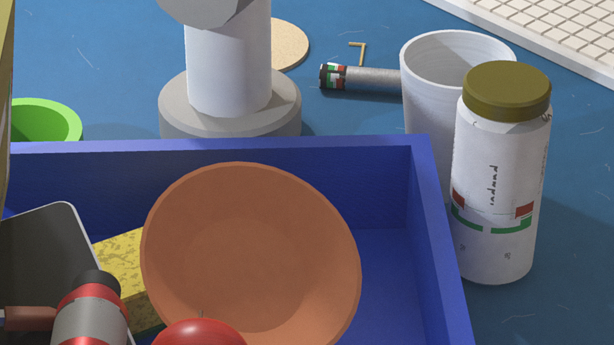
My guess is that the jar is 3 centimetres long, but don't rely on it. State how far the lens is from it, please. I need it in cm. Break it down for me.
Physical span ≈ 15.3 cm
Edge pixels: (489, 285), (508, 60)
Span in pixels = sqrt((508 - 489)^2 + (285 - 60)^2) = 226 px
Focal length ≈ 1320 px
Distance = focal length * physical span / span in pixels = 1320 * 15.3 / 226 = 89.4 cm
